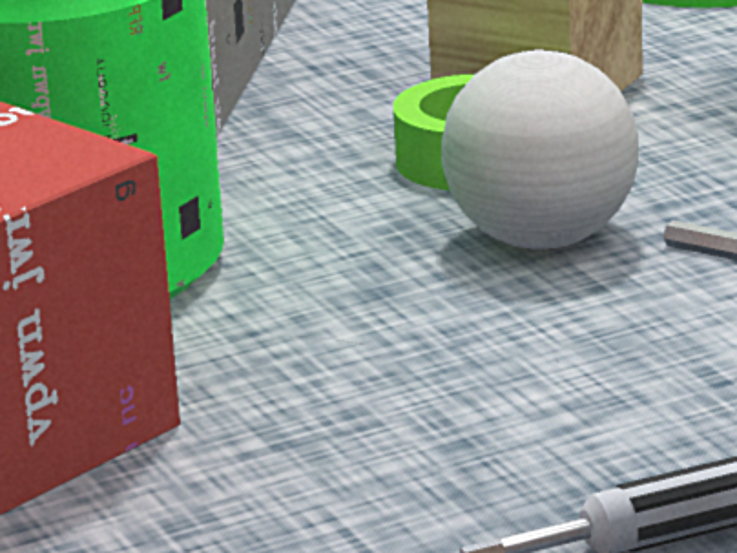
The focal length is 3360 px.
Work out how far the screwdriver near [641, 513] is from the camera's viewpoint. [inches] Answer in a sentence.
I'd say 31.4in.
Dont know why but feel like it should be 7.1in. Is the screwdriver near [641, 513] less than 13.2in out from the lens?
No.
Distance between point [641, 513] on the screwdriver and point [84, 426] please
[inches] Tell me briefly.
Roughly 5.8in in a straight line.
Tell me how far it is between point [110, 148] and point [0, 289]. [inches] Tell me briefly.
2.1in or so.
